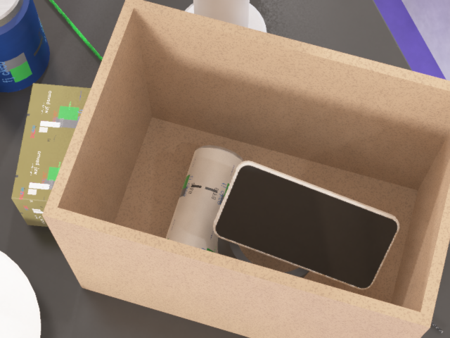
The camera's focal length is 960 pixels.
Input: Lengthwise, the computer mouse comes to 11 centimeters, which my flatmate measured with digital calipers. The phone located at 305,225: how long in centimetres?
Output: 15.3 cm
